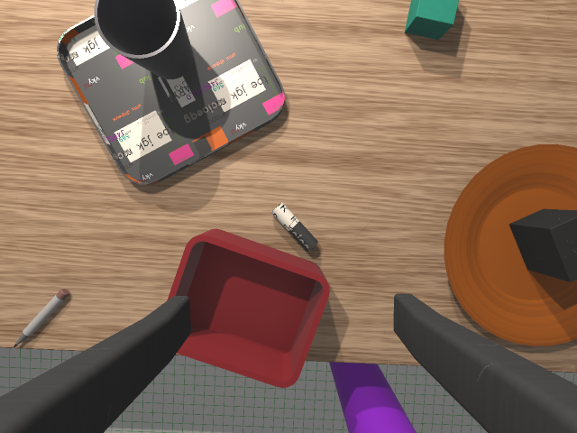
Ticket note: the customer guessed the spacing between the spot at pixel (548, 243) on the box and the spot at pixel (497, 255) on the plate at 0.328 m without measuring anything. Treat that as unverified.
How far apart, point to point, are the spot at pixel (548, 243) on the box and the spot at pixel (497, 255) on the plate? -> Around 0.061 m.
